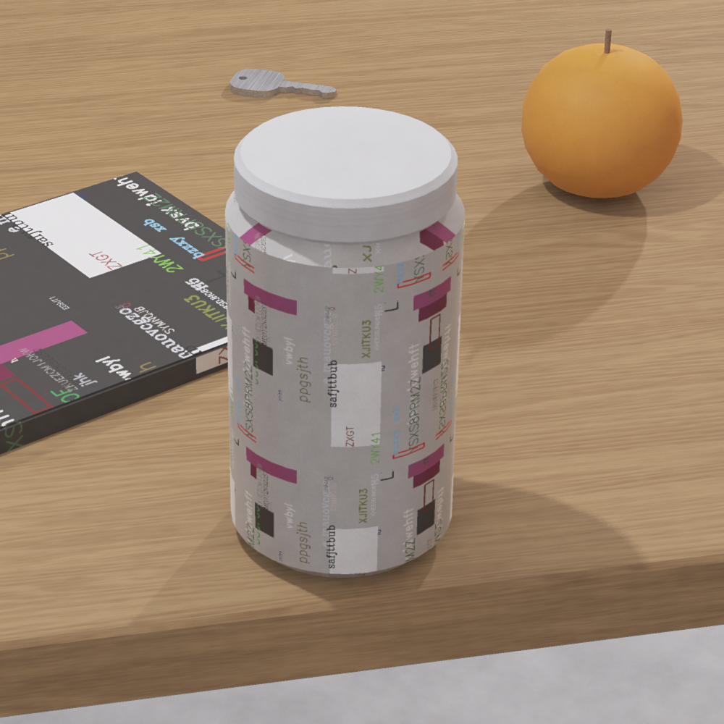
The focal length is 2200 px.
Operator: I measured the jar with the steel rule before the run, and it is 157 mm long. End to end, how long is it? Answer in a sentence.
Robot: It's 157 mm long.
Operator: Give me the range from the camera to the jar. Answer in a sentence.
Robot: It's 690 mm away.
